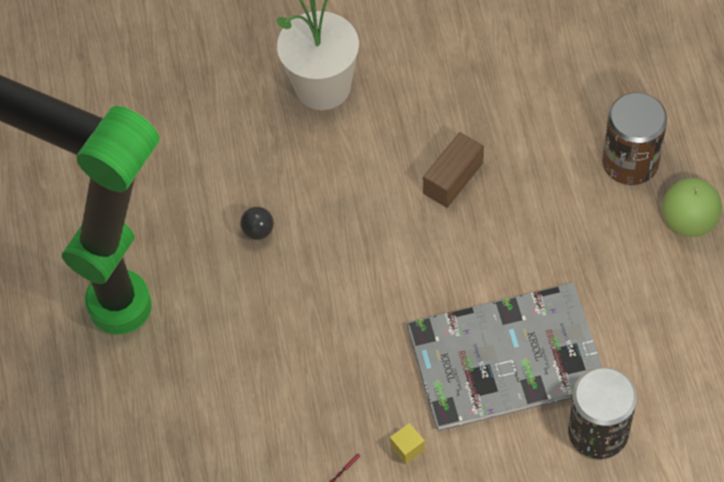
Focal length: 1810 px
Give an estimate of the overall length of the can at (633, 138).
0.12 meters.

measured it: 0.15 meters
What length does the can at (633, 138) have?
0.15 meters.

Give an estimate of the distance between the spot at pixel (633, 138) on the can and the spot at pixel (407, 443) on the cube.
0.59 meters.

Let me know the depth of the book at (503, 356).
2.77 meters.

